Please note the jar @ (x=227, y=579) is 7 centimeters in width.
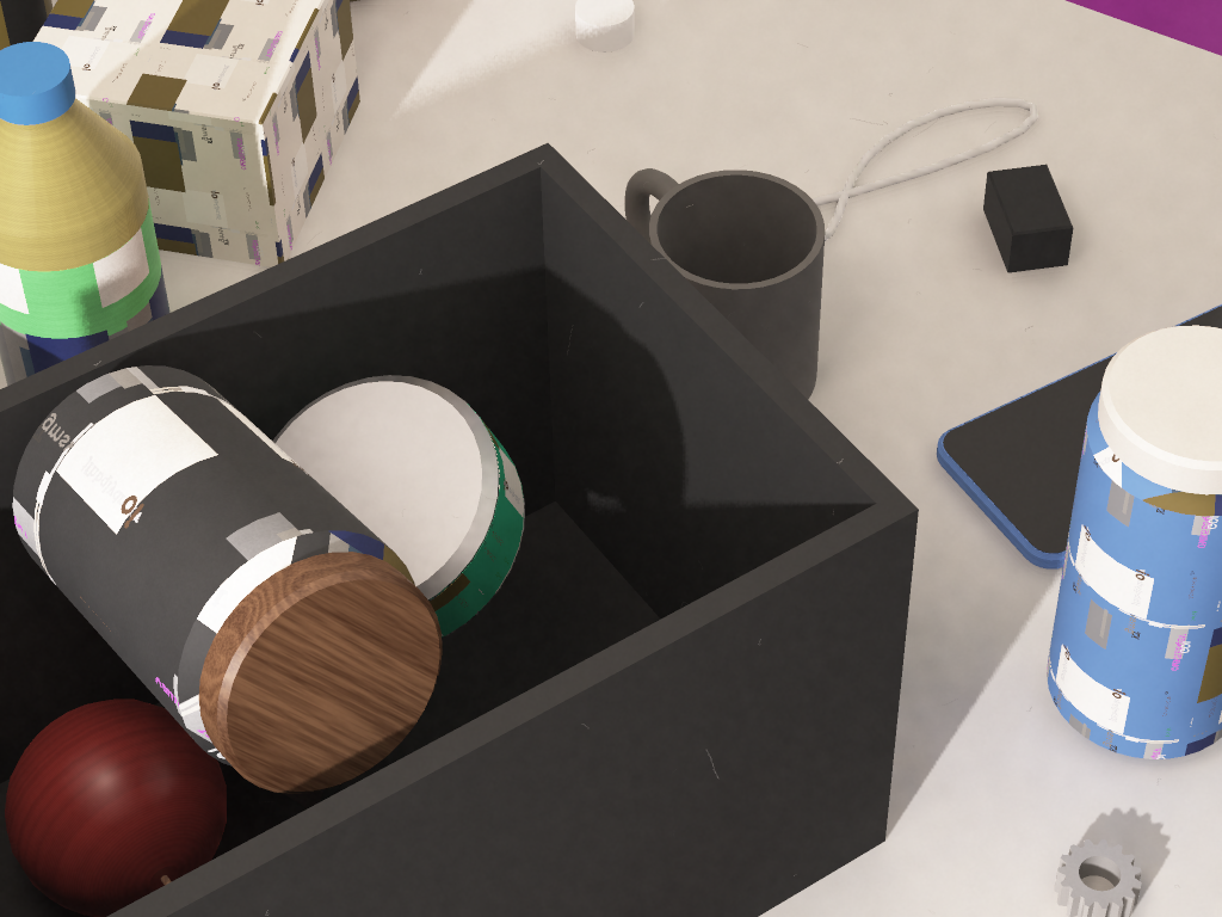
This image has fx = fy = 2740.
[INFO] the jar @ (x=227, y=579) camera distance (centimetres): 70
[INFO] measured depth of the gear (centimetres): 86
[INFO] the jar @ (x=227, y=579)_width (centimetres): 7
